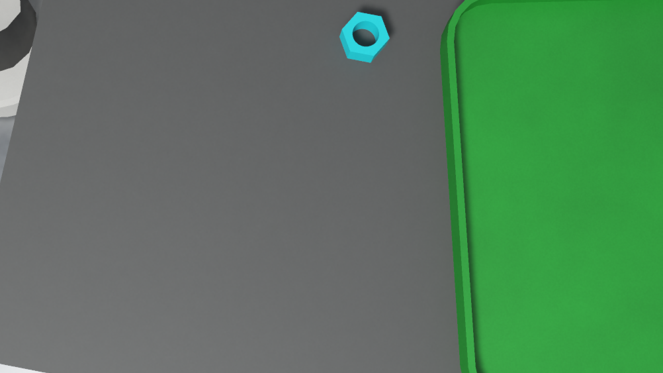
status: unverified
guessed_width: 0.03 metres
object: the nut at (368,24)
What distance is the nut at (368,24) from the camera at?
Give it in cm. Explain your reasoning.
Physical size ≈ 2.4 cm
Opposite edges: (347, 56), (381, 17)
Apparent size = sqrt((381 - 347)^2 + (56 - 17)^2) = 52 px
Focal length ≈ 840 px
Depth = focal length * physical size / apparent size = 840 * 2.4 / 52 = 38.8 cm
